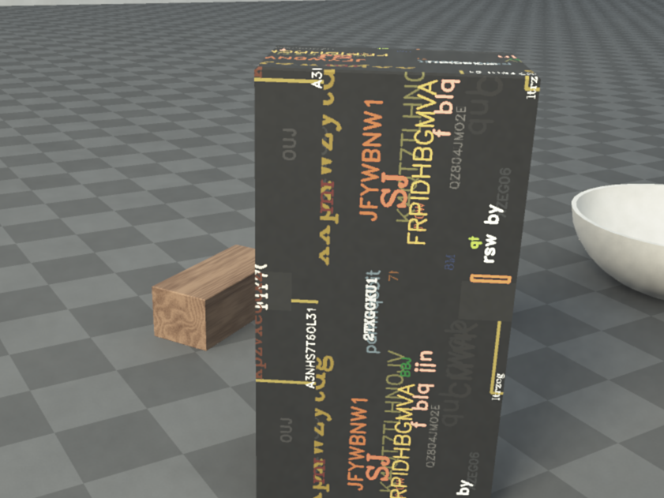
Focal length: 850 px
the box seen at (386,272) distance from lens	30cm
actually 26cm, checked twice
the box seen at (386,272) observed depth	26cm
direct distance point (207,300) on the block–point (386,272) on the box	15cm
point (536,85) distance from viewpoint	24cm
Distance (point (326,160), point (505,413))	16cm
